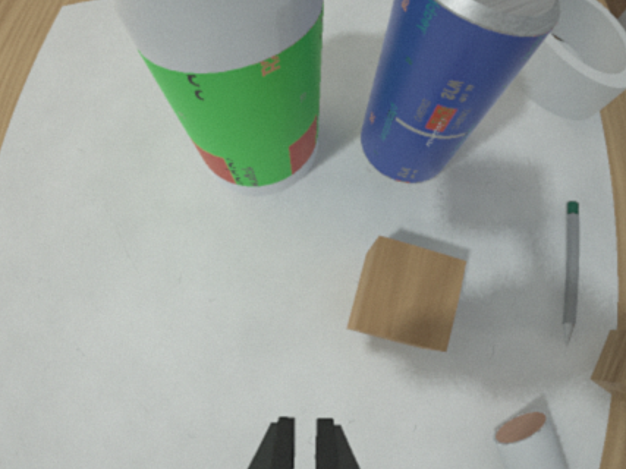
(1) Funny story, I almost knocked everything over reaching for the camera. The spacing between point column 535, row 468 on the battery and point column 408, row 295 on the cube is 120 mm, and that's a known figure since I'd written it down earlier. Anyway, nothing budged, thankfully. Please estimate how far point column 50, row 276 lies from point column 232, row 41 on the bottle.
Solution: about 200 mm
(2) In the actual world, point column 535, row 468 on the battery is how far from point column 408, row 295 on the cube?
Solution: 120 mm
